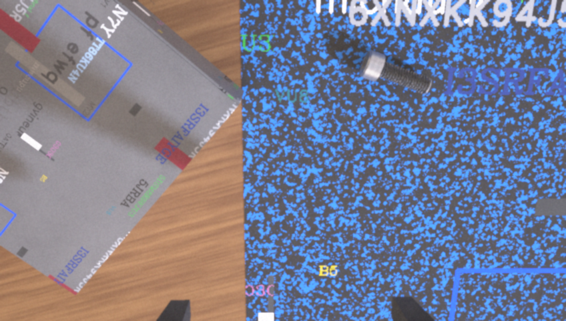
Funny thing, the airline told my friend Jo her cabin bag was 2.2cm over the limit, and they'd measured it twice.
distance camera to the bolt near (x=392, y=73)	21.7cm
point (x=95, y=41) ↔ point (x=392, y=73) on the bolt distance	12.5cm
